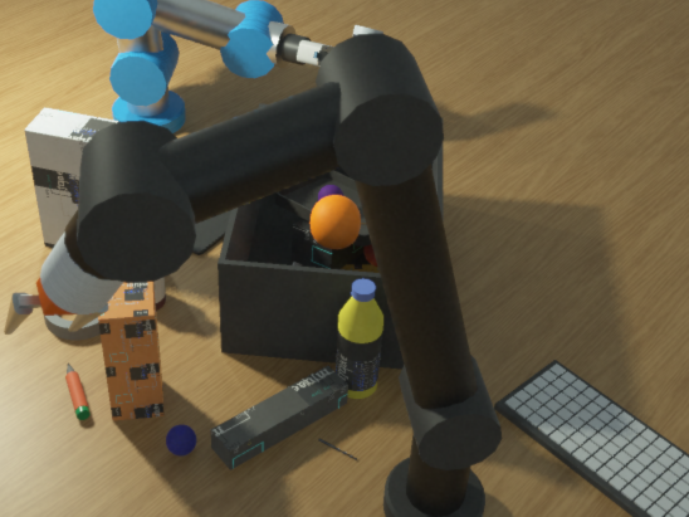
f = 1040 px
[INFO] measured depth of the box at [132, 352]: 1.32 meters
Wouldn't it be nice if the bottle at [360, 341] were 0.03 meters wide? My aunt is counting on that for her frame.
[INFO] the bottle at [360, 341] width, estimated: 0.06 meters
